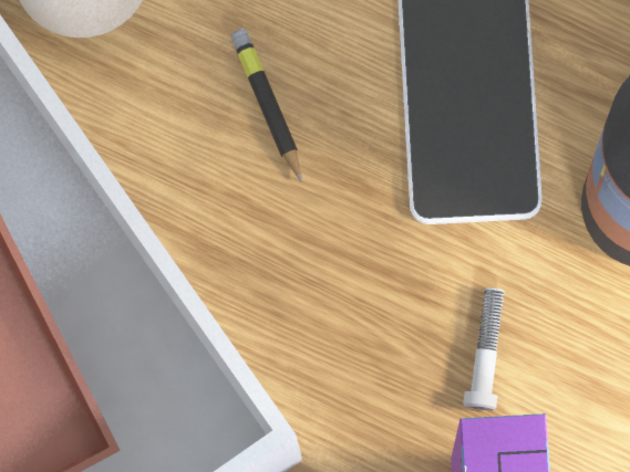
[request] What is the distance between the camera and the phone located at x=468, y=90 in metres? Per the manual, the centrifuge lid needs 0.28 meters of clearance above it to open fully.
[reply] The depth is 1.52 meters.
